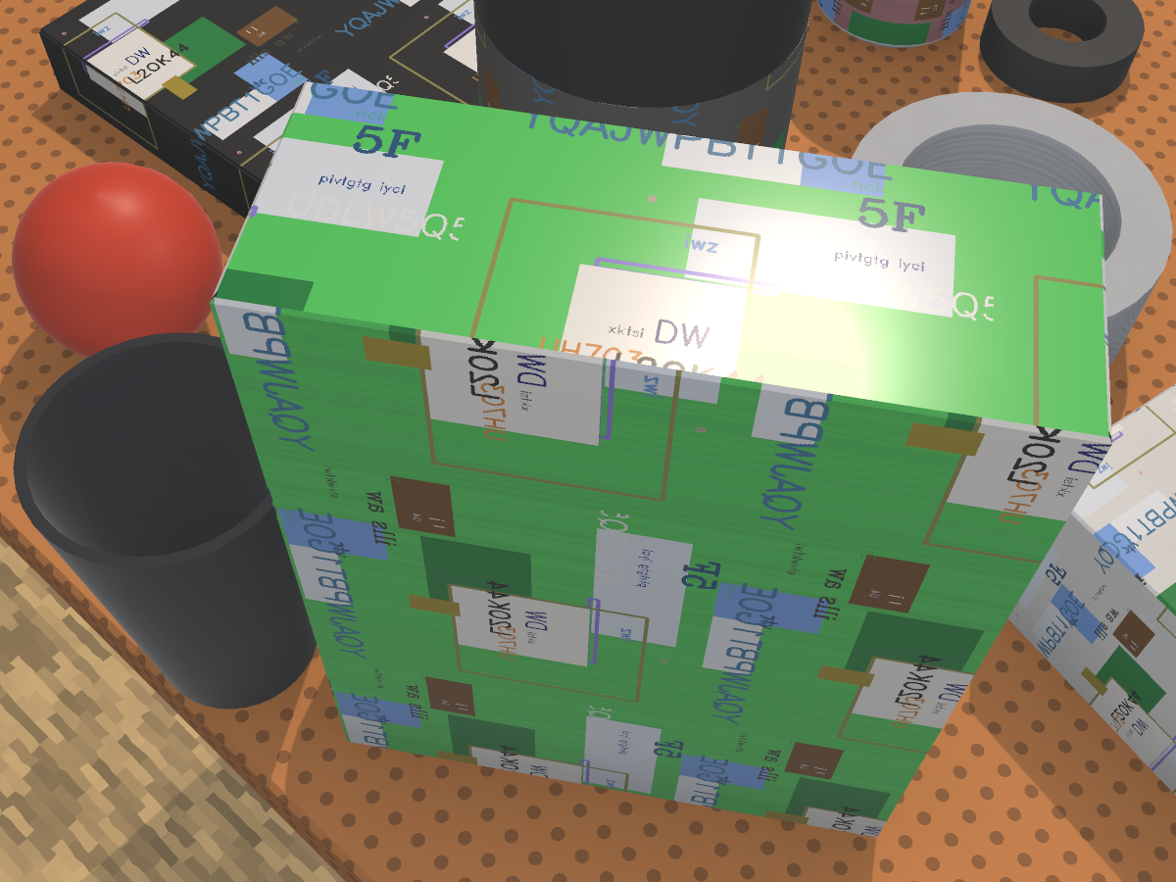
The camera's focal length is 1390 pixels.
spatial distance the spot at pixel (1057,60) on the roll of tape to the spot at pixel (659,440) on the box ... 38.2 centimetres
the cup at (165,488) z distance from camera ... 39.8 centimetres
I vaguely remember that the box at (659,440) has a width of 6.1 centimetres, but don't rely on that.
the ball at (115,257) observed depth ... 43.5 centimetres
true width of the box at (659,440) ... 15.5 centimetres
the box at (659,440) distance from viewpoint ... 25.3 centimetres
